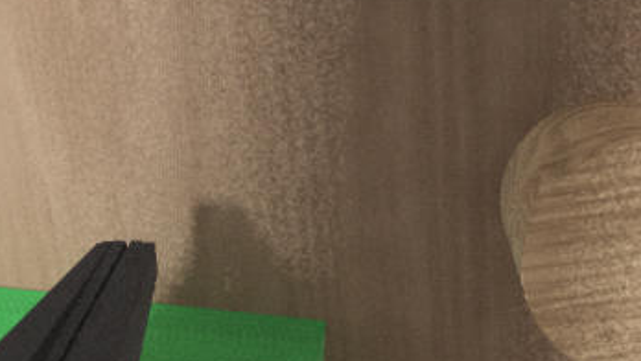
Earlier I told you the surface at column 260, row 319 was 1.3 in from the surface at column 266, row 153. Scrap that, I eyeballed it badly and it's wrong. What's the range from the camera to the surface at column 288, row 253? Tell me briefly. It's roughly 7.6 in from the lens.
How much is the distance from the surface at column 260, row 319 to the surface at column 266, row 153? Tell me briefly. approx 1.7 in
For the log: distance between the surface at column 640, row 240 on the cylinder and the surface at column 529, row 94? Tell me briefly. They're about 1.8 in apart.
